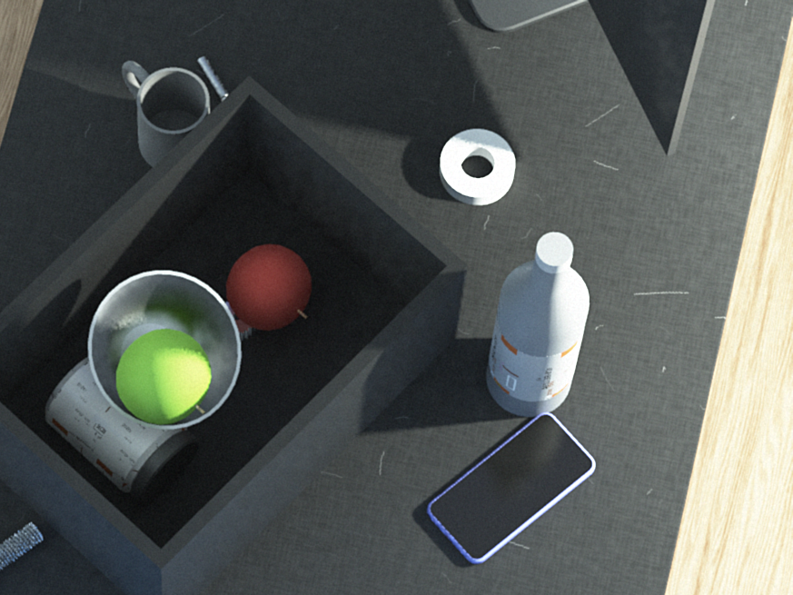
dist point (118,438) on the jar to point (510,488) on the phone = 35 cm
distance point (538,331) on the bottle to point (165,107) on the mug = 47 cm
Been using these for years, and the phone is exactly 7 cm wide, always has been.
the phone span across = 7 cm
